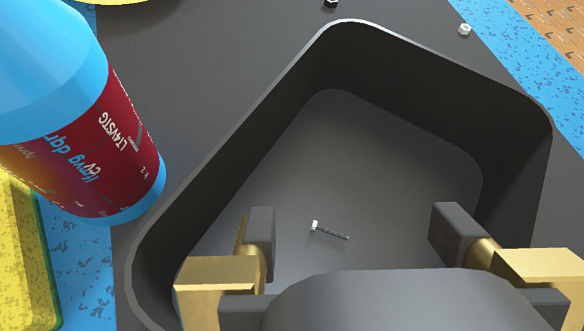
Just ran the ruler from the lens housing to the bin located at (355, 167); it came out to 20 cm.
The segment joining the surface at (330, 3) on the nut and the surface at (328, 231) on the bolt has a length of 20 cm.
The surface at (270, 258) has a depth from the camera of 11 cm.
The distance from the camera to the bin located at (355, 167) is 20 cm.
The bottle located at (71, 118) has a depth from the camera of 11 cm.
